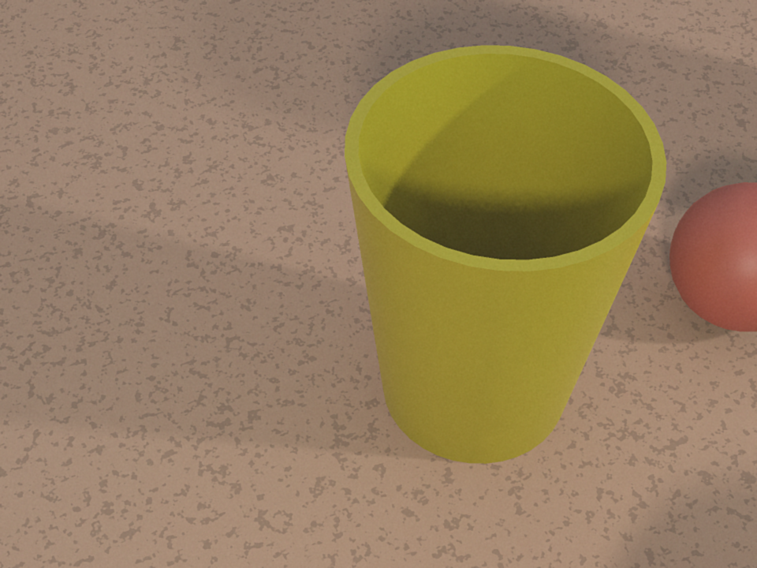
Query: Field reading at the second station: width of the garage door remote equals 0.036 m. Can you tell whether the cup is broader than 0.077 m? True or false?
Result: False.
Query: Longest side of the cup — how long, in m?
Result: 0.1 m.
